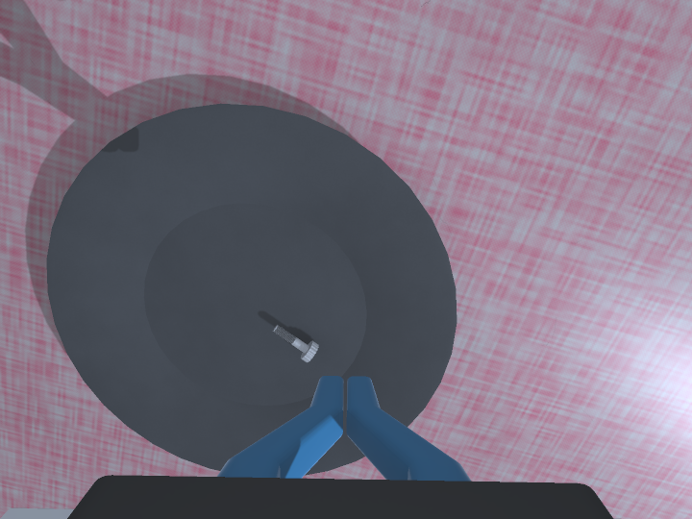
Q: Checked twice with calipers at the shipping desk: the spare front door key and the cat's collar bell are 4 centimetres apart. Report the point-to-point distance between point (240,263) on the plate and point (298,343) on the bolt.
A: Roughly 5.6 centimetres.
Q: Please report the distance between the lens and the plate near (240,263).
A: Roughly 22 centimetres.
